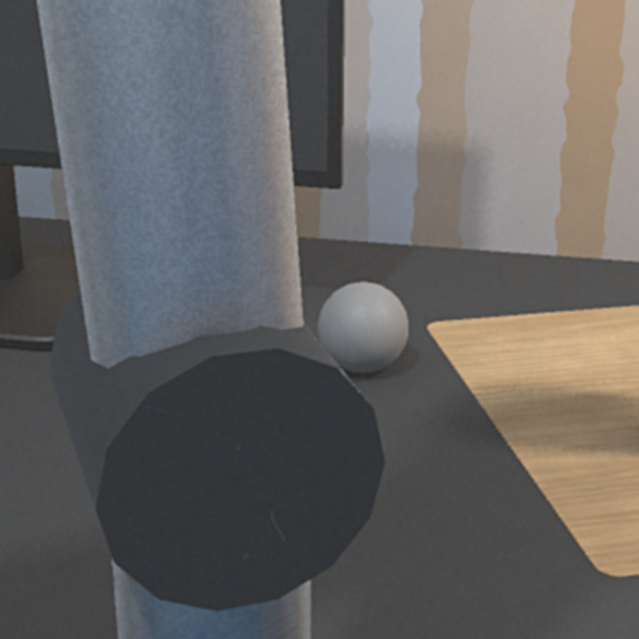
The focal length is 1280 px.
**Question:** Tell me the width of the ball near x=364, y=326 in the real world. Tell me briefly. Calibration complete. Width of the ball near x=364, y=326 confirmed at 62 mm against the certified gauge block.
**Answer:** I'll go with the given 62 mm.

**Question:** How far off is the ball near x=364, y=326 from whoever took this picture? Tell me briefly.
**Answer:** It's 888 mm away.

